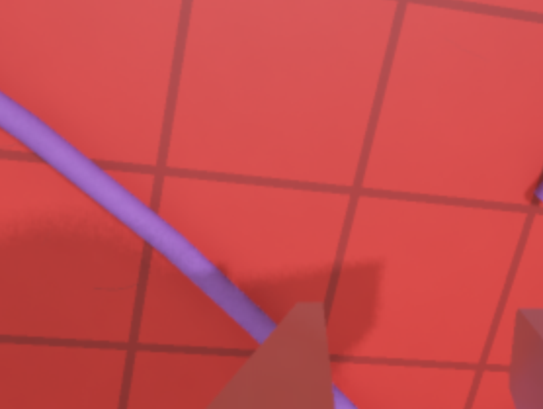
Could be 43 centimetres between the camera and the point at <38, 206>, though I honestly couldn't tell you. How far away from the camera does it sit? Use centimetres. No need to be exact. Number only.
19
